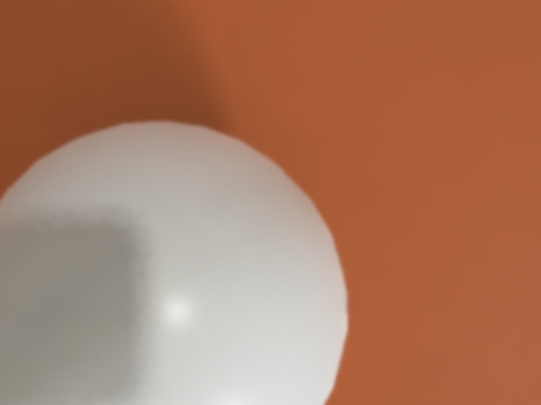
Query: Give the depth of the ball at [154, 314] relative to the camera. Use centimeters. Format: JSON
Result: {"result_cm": 11.6}
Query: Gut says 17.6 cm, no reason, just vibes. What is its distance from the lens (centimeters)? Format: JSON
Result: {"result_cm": 11.6}
